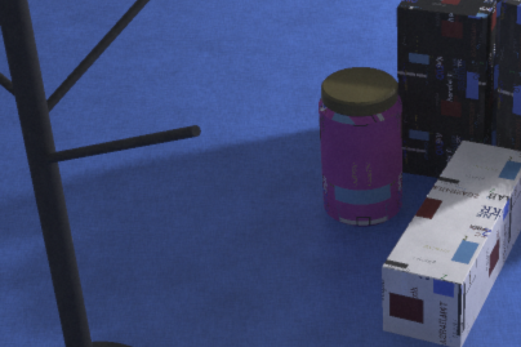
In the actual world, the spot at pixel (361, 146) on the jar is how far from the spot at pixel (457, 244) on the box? Looks like 145mm.
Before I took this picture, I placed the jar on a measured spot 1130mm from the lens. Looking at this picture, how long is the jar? 149mm.
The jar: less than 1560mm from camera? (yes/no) Yes.
